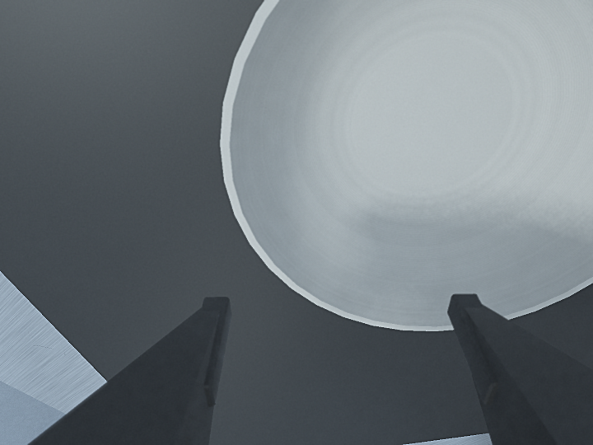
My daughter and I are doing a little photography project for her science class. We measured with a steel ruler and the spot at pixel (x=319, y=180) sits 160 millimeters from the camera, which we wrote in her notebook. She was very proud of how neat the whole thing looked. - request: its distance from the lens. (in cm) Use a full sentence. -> In camera coordinates, the spot at pixel (x=319, y=180) has a depth of 16 centimeters.
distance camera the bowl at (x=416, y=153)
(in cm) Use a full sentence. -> Along the camera's viewing axis, the bowl at (x=416, y=153) is 15.9 centimeters out.
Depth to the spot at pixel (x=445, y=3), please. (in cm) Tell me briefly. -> The spot at pixel (x=445, y=3) sits 12.8 centimeters from the camera.
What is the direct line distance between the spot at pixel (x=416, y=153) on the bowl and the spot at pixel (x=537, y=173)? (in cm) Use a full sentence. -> The vector from the spot at pixel (x=416, y=153) on the bowl to the spot at pixel (x=537, y=173) has a length of 4.6 centimeters.
